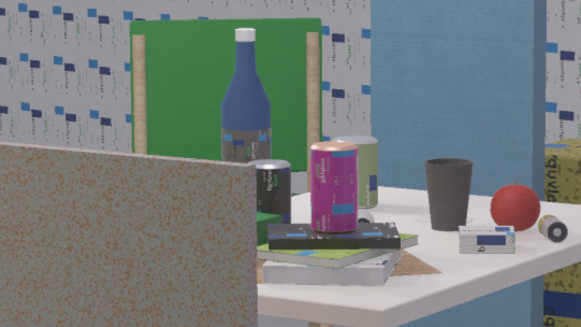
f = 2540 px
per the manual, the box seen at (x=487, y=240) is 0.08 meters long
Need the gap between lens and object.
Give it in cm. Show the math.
Real span = 8.0 cm (your figure)
Opposite edges: (459, 239), (514, 239)
Span in pixels = 514 − 459 = 55 px
Depth = focal length × real span ÷ span in pixels = 2540 × 8.0 ÷ 55 = 369.5 cm
